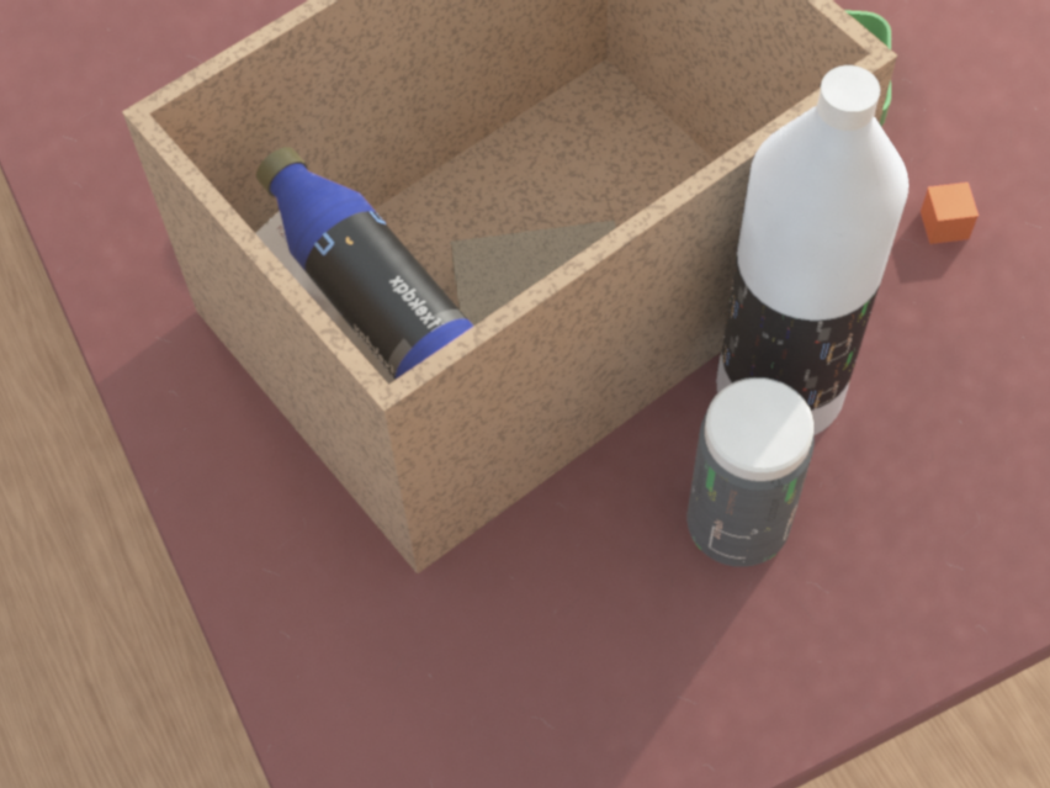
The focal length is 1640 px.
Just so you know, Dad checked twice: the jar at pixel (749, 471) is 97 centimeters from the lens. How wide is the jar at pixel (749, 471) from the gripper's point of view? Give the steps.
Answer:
Distance = 97.0 cm (from the question)
Edge pixels: (695, 459), (803, 486)
Size in pixels = √((803 - 695)² + (486 - 459)²) = 111 px
True size = distance · size in pixels / focal length = 97.0 · 111 / 1640 = 6.6 cm
